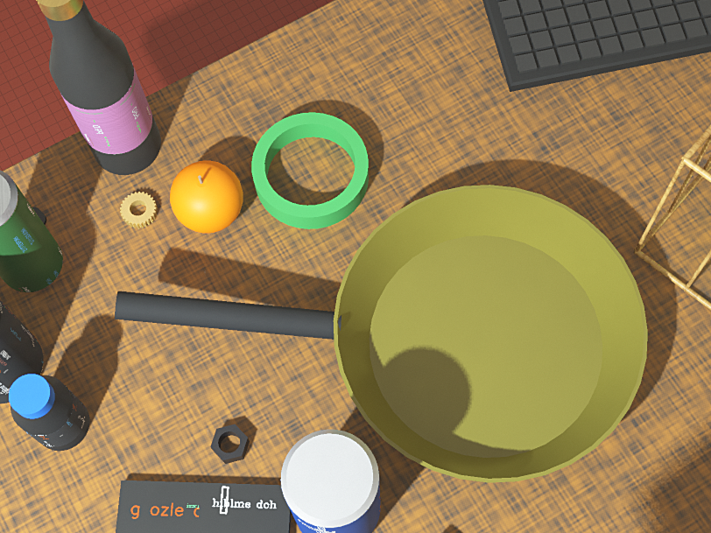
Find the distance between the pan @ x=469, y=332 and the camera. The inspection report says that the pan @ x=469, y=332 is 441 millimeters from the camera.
The answer is 441 millimeters.
